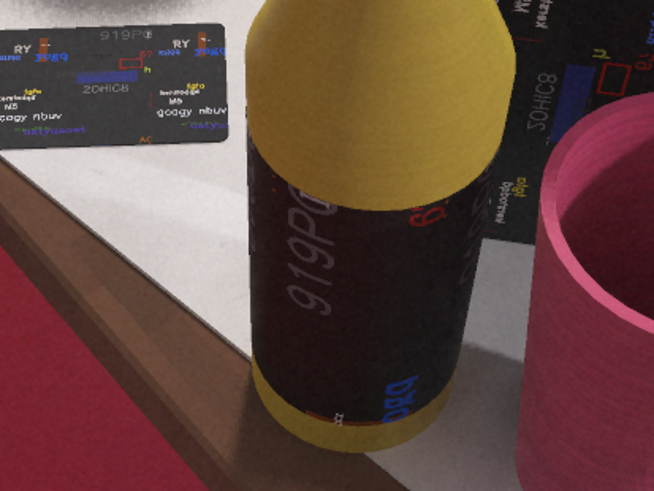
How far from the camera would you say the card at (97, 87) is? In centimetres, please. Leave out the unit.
46
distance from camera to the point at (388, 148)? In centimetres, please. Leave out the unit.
28
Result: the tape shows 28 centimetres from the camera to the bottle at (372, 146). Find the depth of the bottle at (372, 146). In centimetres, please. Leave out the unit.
28
